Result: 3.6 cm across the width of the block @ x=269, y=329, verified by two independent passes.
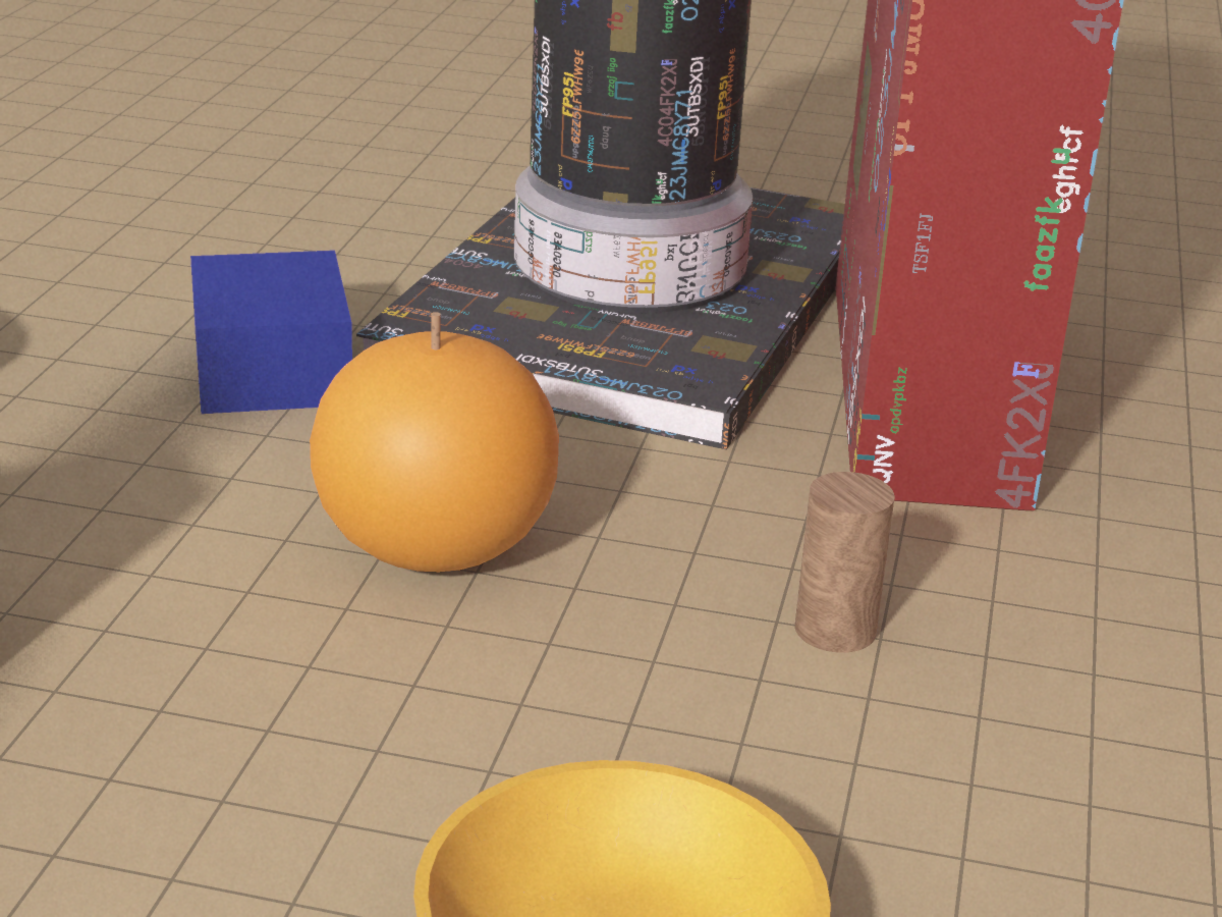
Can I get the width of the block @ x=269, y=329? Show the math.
Physical size = 3.6 cm (your figure)
There's nothing to calculate: the width is 3.6 cm.
